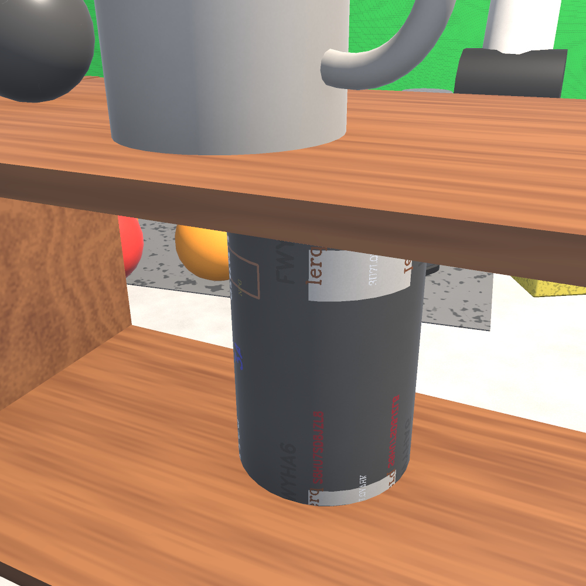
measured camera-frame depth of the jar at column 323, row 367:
24.4 cm
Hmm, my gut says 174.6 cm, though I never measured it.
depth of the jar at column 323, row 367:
24.4 cm
